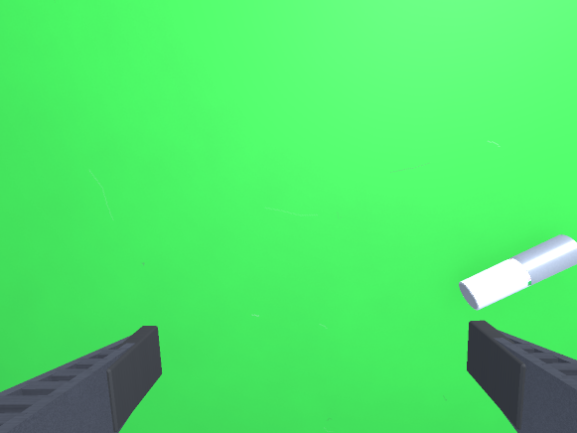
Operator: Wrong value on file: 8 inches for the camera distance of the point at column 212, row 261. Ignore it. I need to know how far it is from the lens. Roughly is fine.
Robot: Roughly 6 inches.
